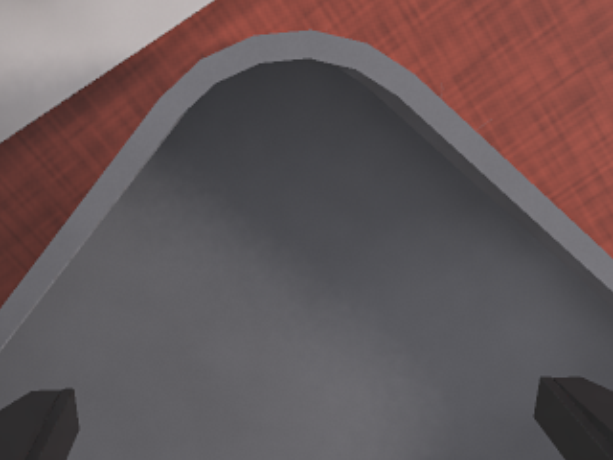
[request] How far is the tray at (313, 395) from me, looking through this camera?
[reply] Close to 210 mm.
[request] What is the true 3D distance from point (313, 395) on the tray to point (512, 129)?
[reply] Looks like 113 mm.
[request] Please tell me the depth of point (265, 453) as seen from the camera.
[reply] It's roughly 215 mm from the lens.
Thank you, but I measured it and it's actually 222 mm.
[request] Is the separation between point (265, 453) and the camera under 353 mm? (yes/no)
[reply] Yes.
